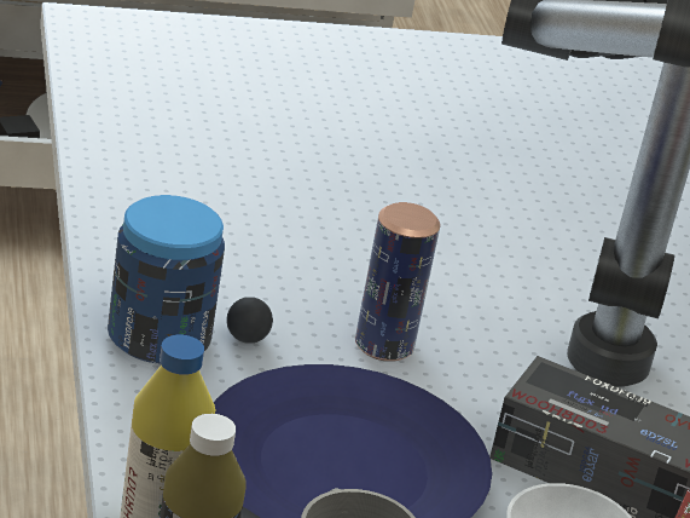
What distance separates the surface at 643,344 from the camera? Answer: 1.76 metres
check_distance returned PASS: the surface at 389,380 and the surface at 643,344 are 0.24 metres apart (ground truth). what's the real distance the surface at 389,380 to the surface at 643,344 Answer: 0.24 metres
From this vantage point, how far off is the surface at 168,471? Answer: 1.39 metres
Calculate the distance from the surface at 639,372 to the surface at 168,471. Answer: 0.53 metres
